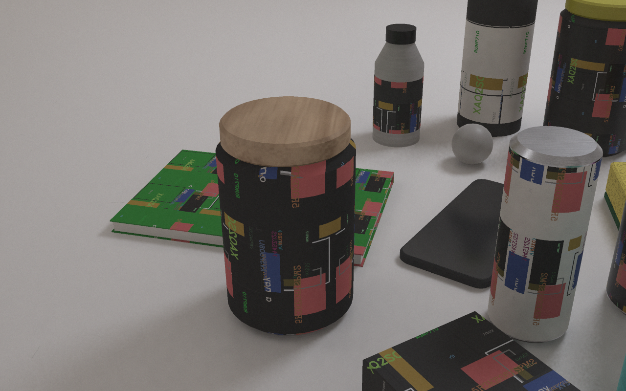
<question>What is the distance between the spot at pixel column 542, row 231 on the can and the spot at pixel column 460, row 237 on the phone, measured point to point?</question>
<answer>Approx. 5.7 inches.</answer>
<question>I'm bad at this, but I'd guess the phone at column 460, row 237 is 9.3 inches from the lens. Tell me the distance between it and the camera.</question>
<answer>Approx. 22.2 inches.</answer>
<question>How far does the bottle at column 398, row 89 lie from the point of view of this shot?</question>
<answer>Approx. 27.9 inches.</answer>
